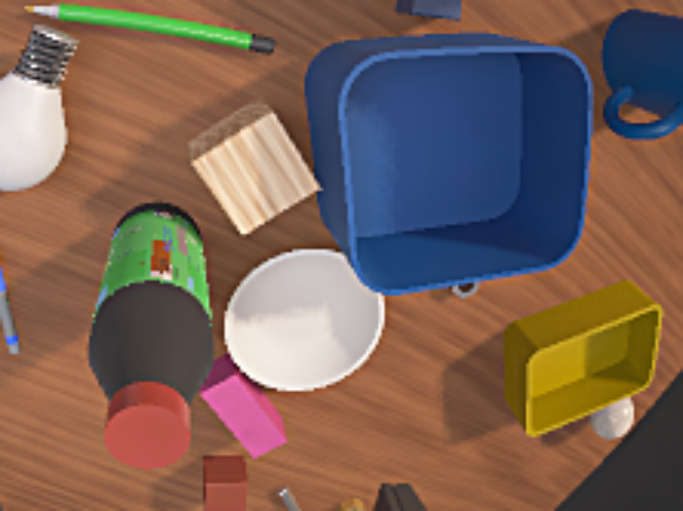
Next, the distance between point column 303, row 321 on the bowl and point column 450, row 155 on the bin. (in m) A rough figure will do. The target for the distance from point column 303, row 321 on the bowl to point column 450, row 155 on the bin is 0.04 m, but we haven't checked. 0.14
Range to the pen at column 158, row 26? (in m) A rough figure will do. 0.28
